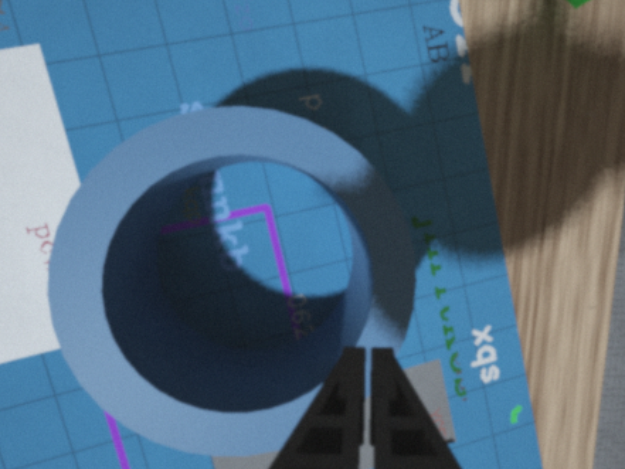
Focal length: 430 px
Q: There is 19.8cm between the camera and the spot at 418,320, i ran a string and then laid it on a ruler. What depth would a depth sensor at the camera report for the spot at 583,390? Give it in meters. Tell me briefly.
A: Depth: 0.208 m.
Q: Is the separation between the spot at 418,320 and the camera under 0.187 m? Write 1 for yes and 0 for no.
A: 0
